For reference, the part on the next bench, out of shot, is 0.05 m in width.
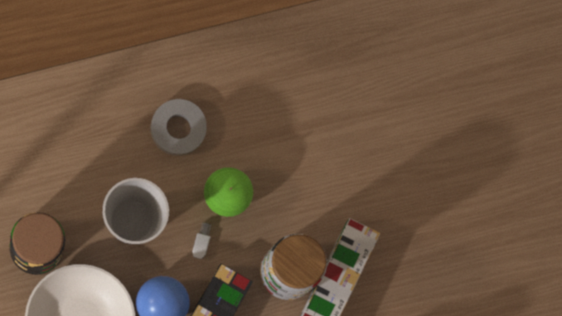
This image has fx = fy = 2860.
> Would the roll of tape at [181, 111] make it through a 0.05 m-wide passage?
No.
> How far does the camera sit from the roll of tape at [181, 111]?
Approx. 3.64 m.
